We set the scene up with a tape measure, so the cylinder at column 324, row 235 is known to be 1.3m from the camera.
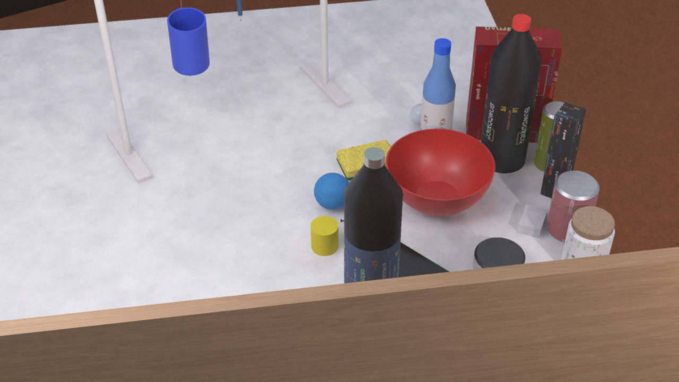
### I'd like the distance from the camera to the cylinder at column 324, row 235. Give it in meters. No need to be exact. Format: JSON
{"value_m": 1.3}

